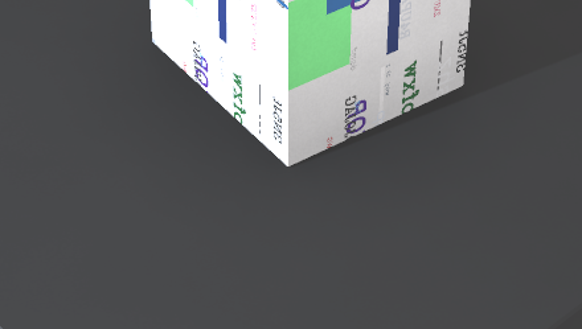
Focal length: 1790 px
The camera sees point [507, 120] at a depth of 19.3 in.
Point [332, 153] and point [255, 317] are 2.5 in apart.
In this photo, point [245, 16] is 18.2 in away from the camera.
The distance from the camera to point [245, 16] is 18.2 in.
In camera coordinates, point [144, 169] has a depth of 18.7 in.
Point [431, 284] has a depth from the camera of 17.4 in.
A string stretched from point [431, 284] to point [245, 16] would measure 3.3 in.
